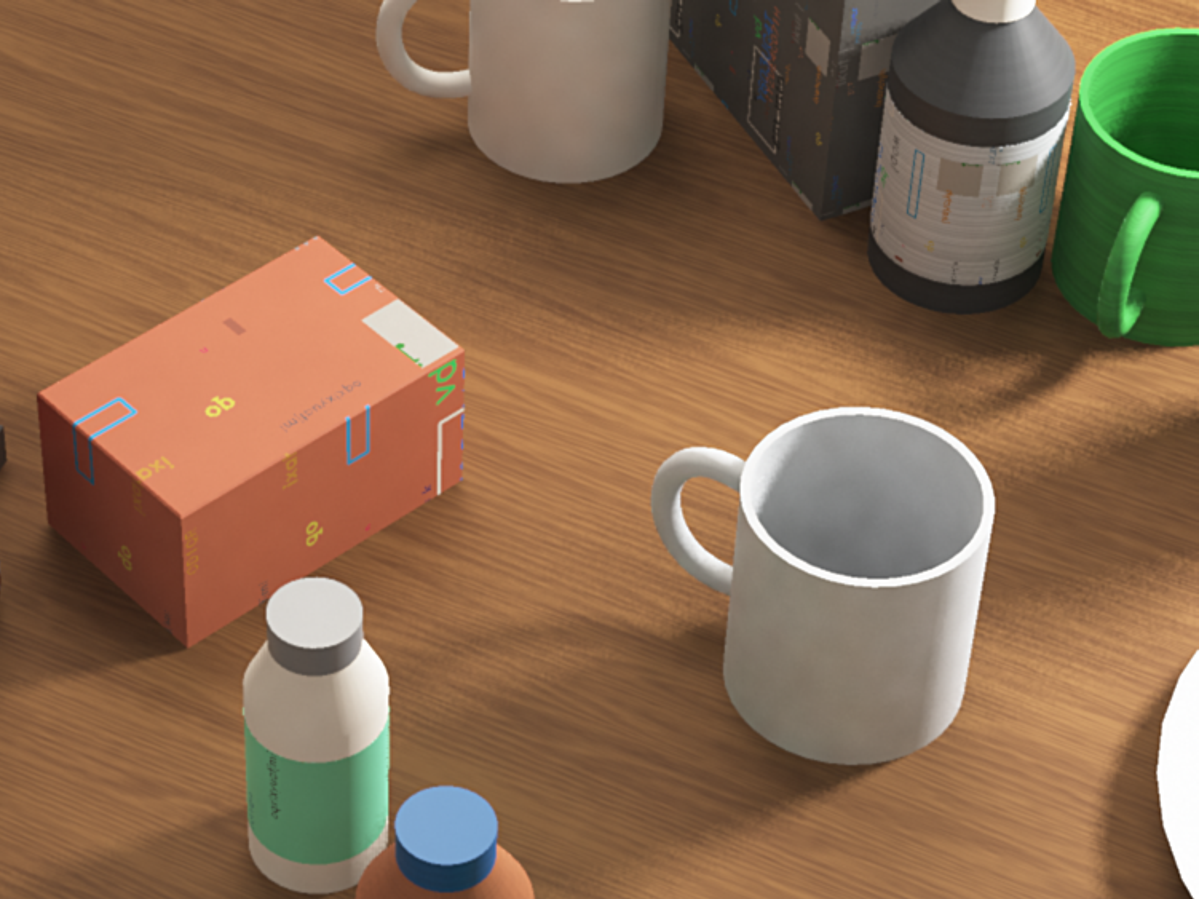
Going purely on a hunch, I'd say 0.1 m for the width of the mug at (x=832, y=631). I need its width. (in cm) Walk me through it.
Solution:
Depth ≈ 127.0 cm
Endpoints: (728, 621), (988, 548)
Size in pixels = √((988 − 728)² + (621 − 548)²) = 270 px
Focal length ≈ 3860 px
Actual size = depth × size in pixels / focal length = 127.0 × 270 / 3860 = 8.9 cm
